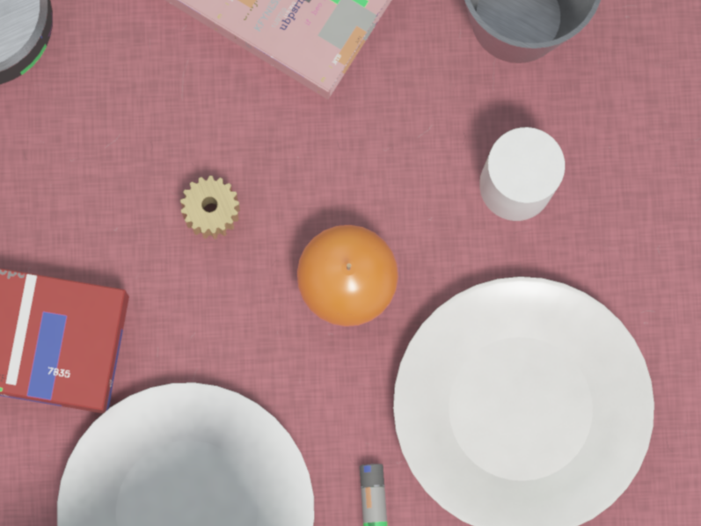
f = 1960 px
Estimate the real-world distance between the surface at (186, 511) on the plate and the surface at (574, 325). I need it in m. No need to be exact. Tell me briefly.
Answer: roughly 0.26 metres
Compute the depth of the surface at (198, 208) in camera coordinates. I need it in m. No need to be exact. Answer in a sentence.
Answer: The camera is 1.18 metres from the surface at (198, 208).
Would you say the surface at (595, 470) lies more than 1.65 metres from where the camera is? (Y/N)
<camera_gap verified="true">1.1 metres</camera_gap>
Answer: N
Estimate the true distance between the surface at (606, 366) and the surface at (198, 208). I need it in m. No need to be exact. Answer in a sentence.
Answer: It comes to 0.25 metres.
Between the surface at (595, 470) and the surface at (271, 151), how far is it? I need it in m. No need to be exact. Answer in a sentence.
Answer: I get 0.26 metres.
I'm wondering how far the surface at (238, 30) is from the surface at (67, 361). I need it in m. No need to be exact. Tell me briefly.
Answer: 0.21 metres
